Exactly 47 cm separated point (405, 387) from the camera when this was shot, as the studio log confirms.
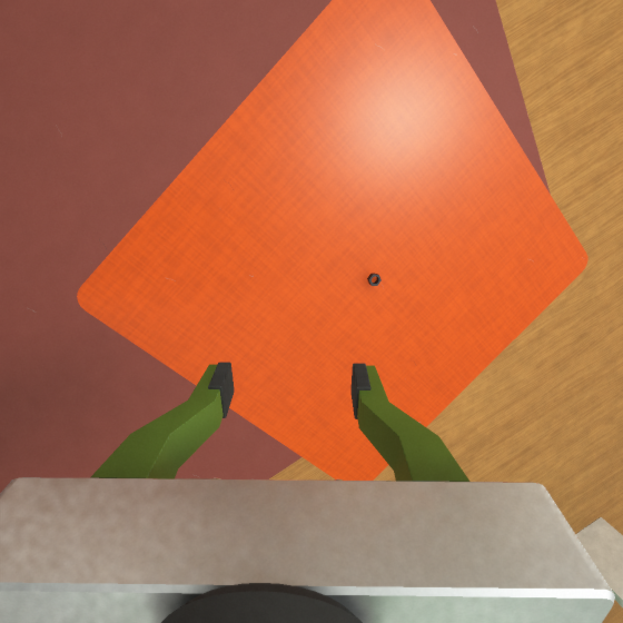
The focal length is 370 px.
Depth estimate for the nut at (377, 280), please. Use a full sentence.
Measured from the camera, the nut at (377, 280) is 41.2 cm away.
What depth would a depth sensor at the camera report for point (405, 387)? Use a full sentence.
The range from the camera to point (405, 387) is 47 cm.
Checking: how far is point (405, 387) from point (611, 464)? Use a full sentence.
The vector from point (405, 387) to point (611, 464) has a length of 213.8 cm.
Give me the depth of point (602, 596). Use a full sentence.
Along the camera's viewing axis, point (602, 596) is 7.4 cm out.
